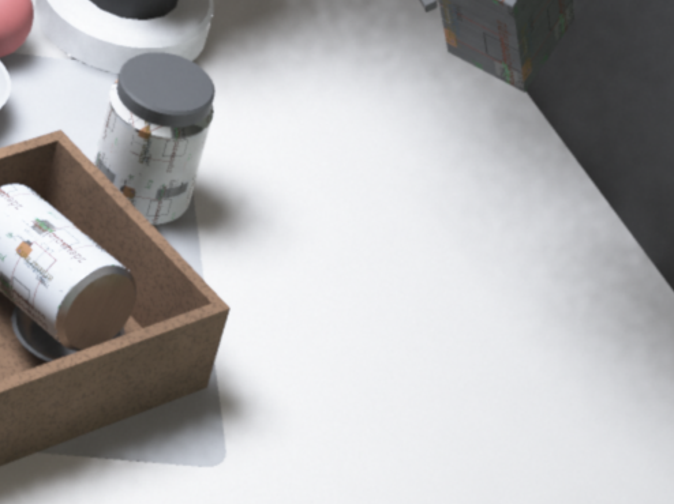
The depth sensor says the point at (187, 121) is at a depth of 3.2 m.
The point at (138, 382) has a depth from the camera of 3.04 m.
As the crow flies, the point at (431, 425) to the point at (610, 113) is 0.48 m.
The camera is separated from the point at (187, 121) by 3.2 m.
